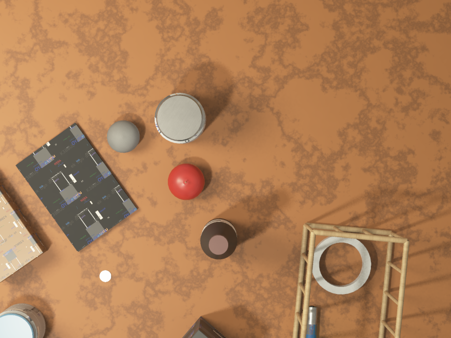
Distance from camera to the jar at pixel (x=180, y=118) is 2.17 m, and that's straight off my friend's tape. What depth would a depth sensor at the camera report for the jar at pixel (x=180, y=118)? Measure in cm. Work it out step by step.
Distance = 217.0 cm (given)
There's nothing to calculate: the depth is 217.0 cm.
